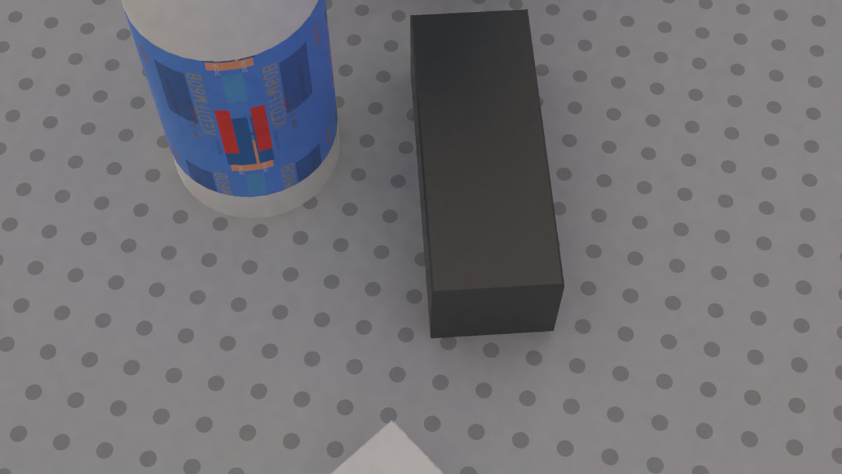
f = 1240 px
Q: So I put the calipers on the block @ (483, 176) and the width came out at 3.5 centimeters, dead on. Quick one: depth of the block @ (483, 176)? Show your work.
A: True size: about 3.5 cm (as stated)
Edges: (418, 178), (548, 168)
Size in the image = sqrt((548 - 418)^2 + (178 - 168)^2) = 130 px
Distance = focal length * true size / size in the image = 1240 * 3.5 / 130 = 33.4 cm
